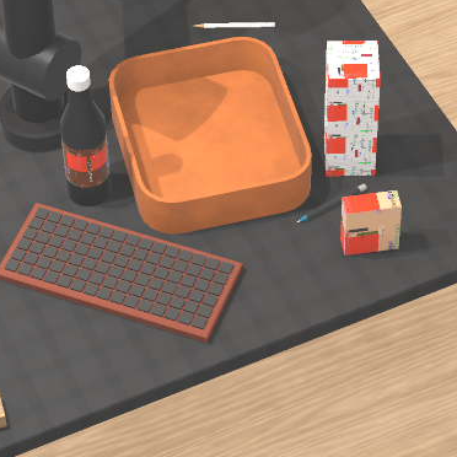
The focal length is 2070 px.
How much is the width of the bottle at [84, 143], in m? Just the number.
0.06
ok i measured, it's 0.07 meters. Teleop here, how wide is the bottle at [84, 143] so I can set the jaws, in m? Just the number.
0.07
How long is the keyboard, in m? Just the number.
0.35
